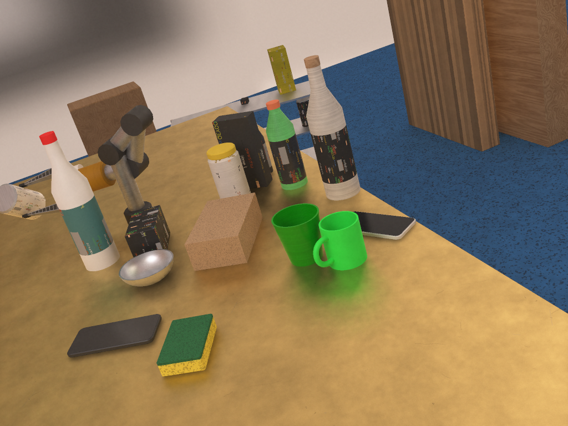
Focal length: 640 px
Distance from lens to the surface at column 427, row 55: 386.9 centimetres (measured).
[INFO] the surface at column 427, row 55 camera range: 386.9 centimetres
